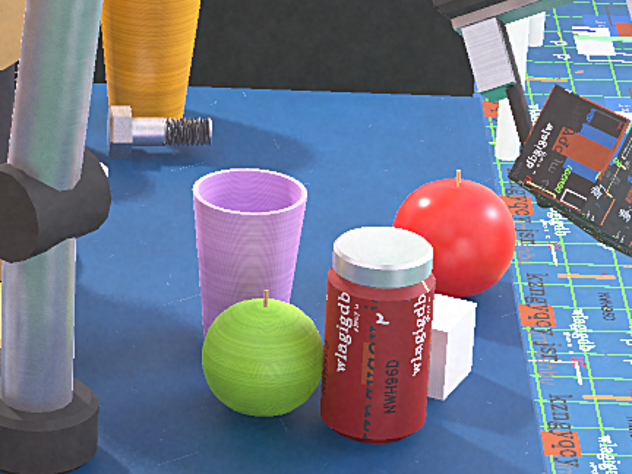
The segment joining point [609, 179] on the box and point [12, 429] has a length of 0.48 m.
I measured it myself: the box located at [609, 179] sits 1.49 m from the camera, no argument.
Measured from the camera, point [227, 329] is 1.92 m away.
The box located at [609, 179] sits 1.49 m from the camera.
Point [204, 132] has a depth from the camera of 2.28 m.
